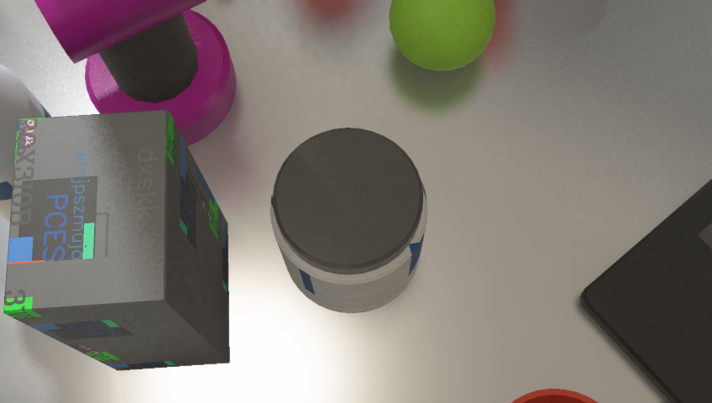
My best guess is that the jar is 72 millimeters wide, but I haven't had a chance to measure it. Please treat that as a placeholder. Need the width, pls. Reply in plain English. roughly 83 millimeters
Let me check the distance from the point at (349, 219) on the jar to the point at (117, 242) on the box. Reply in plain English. Straight line: 125 millimeters.
